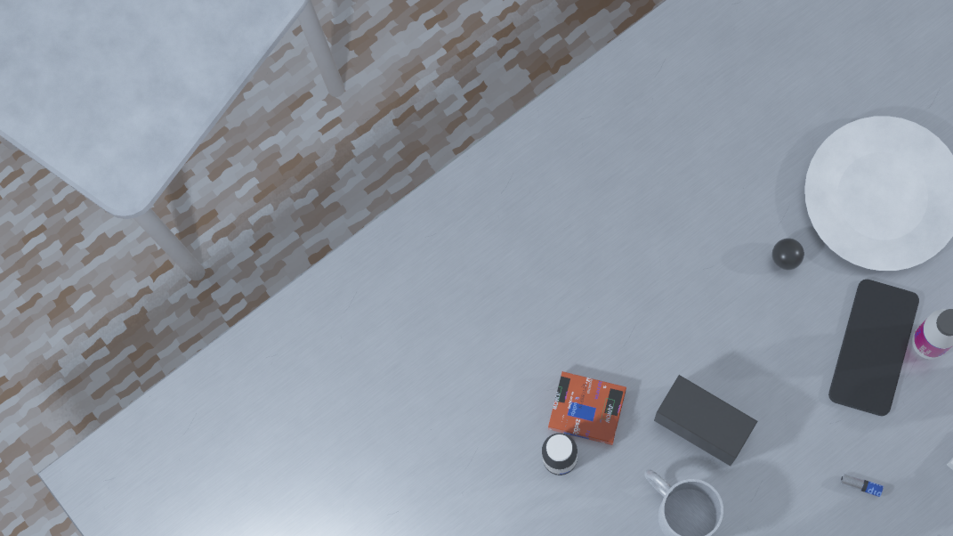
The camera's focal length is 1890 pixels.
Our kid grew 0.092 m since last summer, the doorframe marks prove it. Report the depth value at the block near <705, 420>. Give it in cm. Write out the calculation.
True size ≈ 10.7 cm
Opposite edges: (666, 397), (744, 443)
Apparent size = √((744 − 666)² + (443 − 397)²) = 91 px
Depth = focal length × true size ÷ apparent size = 1890 × 10.7 ÷ 91 = 222.2 cm
